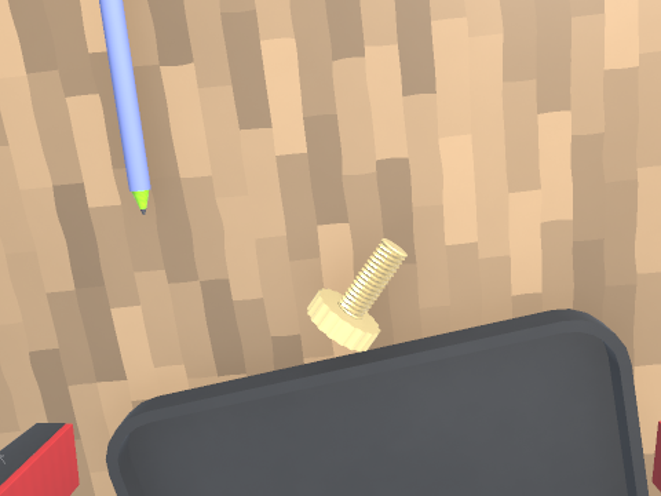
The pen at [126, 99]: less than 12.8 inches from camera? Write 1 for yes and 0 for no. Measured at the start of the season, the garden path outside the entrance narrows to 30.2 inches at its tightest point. 1.
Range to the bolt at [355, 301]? Approximately 11.1 inches.
